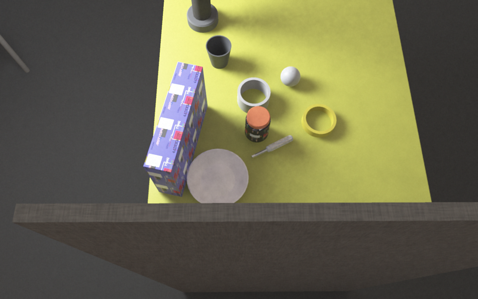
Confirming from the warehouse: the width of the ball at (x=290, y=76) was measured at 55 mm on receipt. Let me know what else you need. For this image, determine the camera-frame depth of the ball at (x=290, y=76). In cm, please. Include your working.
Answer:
True size = 5.5 cm (as stated)
Edges: (283, 83), (297, 69)
Size in the image = sqrt((297 - 283)^2 + (83 - 69)^2) = 20 px
Focal length: about 400 px
Distance from the camera = focal length * true size / size in the image = 400 * 5.5 / 20 = 110.0 cm
